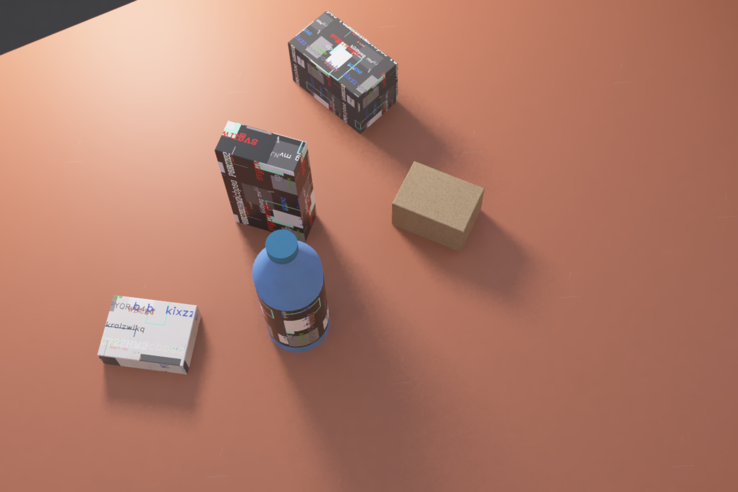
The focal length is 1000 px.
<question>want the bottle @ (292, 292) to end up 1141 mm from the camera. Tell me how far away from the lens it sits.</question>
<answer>Relative to the camera, the bottle @ (292, 292) sits at a depth of 956 mm.</answer>
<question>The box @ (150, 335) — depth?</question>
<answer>The depth of the box @ (150, 335) is 1068 mm.</answer>
